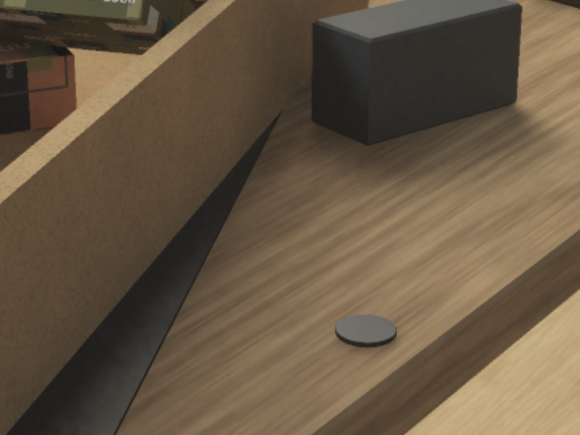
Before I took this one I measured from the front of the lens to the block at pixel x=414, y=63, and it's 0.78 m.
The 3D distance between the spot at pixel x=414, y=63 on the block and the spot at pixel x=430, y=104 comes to 0.03 m.
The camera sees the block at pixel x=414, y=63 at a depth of 0.78 m.
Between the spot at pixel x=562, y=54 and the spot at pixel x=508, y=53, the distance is 0.11 m.
